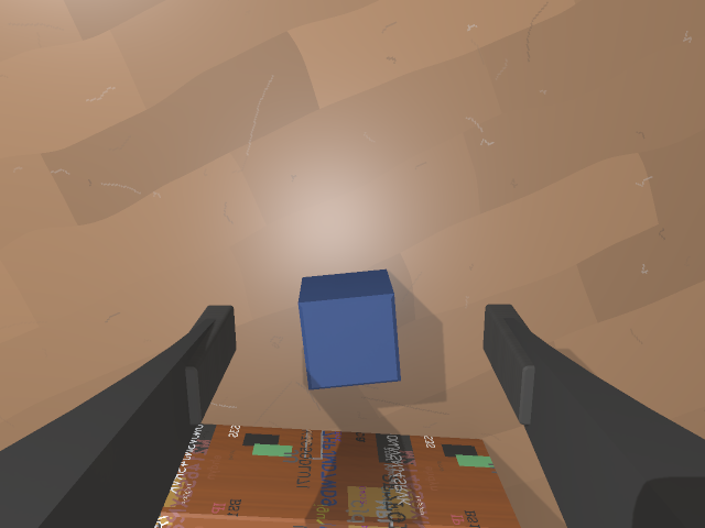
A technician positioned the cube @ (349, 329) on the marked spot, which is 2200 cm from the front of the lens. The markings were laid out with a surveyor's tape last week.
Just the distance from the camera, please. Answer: It looks closer to 18 cm, so I'd double-check that 2200 cm.
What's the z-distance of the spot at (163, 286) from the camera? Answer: I'd say 20 cm.
